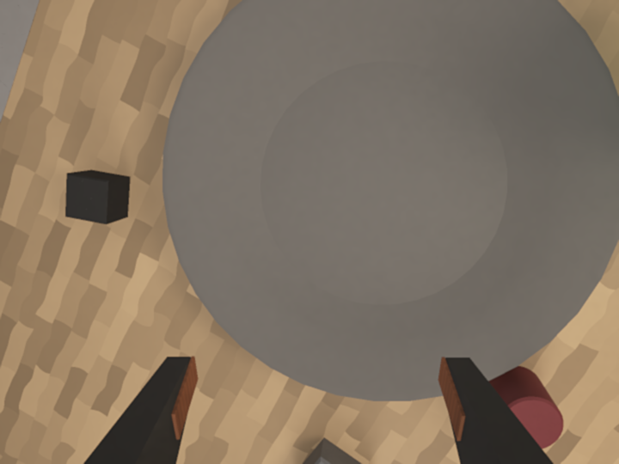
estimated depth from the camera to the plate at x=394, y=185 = 25 centimetres
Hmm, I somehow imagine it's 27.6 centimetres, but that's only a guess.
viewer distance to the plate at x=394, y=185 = 25 centimetres
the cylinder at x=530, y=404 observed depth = 23.3 centimetres
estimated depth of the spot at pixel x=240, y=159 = 25.6 centimetres
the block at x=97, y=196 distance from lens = 25.5 centimetres
